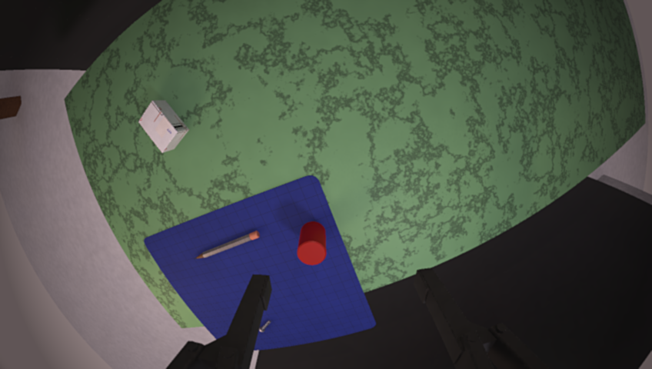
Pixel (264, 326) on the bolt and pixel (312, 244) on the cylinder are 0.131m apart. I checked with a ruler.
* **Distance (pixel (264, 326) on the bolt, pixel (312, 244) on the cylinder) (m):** 0.131
